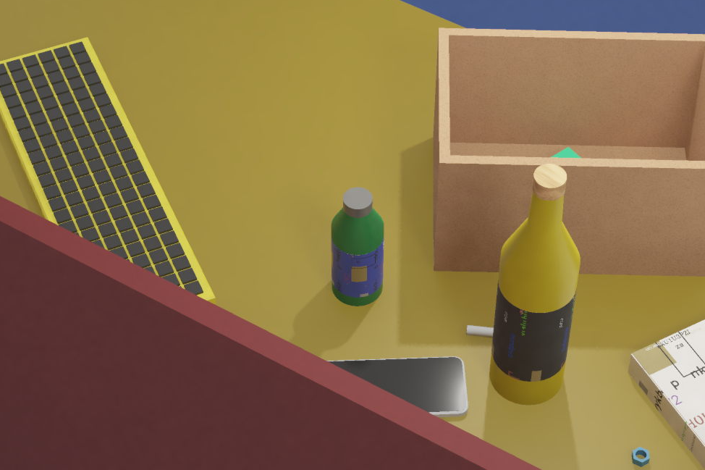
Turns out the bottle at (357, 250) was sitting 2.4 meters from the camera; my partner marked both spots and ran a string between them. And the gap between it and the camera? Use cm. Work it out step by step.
Distance = 240.0 cm (as stated)
There's nothing to calculate: the depth is 240.0 cm.
